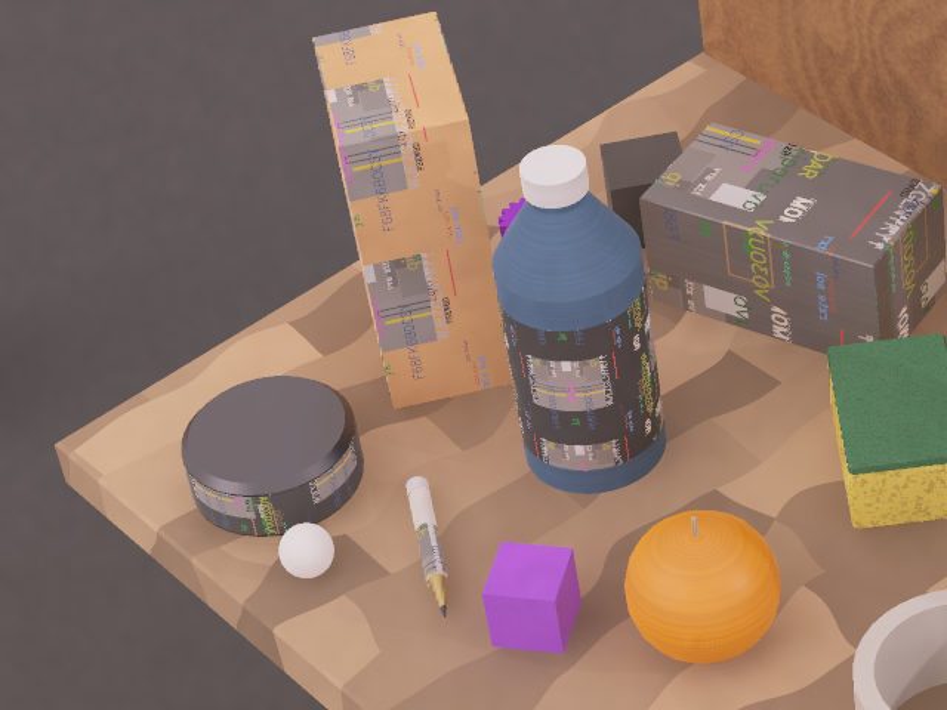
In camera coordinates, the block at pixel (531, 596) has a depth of 127 cm.
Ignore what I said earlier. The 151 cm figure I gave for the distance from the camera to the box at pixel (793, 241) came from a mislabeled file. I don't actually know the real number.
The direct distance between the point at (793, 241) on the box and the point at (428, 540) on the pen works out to 23 cm.
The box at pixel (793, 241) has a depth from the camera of 138 cm.
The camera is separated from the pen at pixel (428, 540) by 134 cm.
